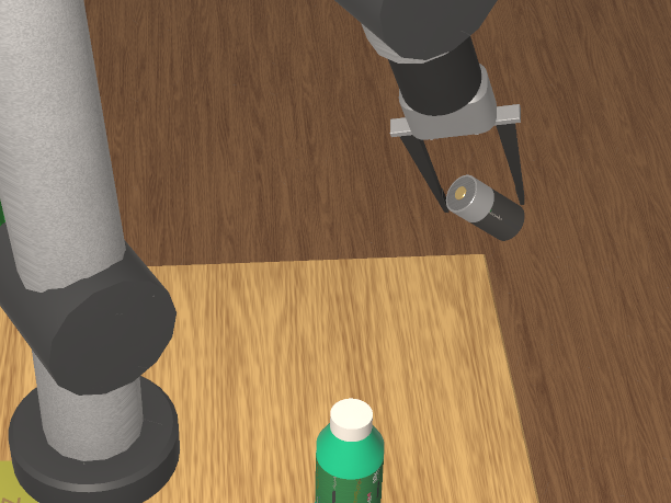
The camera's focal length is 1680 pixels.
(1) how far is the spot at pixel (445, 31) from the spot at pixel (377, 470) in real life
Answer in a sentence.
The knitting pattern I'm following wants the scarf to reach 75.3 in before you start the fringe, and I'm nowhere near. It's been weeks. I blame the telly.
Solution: The straight-line distance between the spot at pixel (377, 470) and the spot at pixel (445, 31) is 12.6 in.
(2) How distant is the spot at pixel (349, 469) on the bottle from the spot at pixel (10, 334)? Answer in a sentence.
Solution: From the spot at pixel (349, 469) on the bottle to the spot at pixel (10, 334) it is 14 in.
